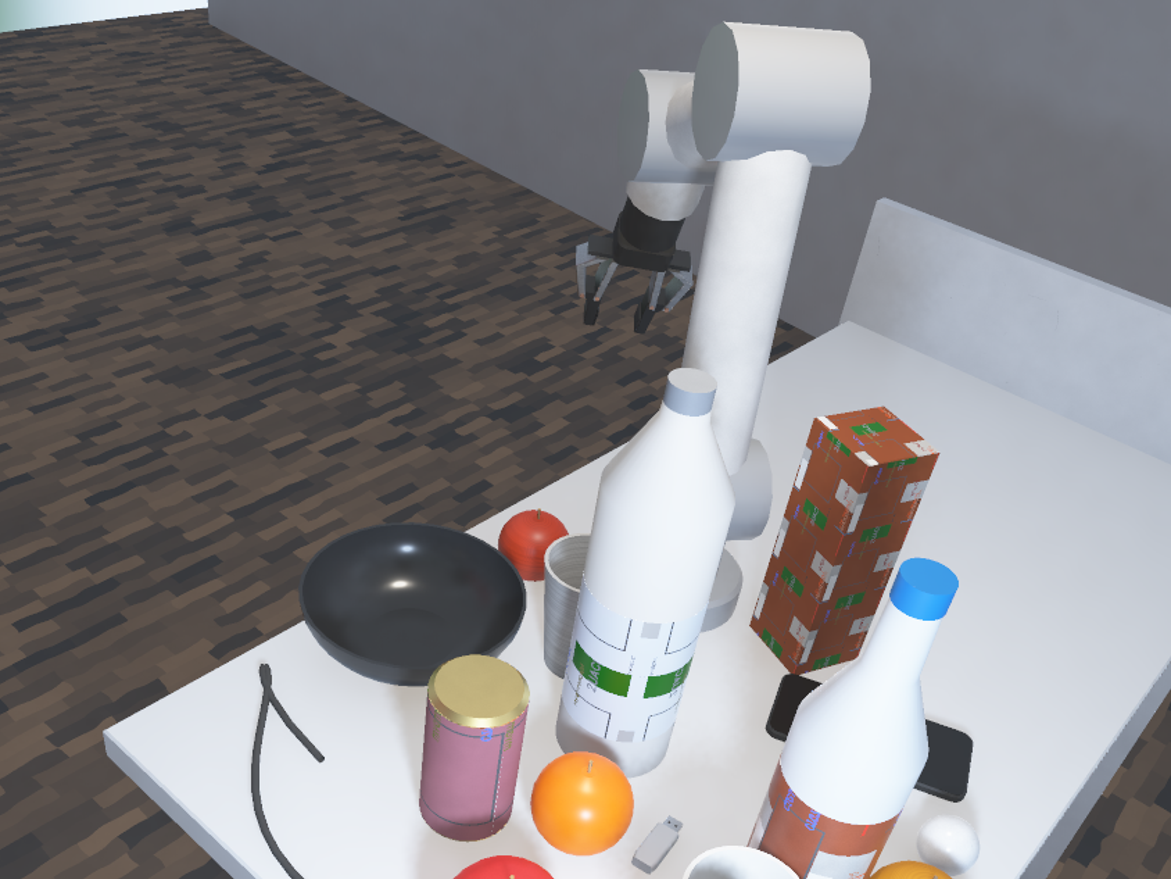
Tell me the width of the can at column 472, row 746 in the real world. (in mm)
about 63 mm
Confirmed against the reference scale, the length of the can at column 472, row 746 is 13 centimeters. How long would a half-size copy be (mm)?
65 mm
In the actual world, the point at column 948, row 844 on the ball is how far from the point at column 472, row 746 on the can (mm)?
about 341 mm
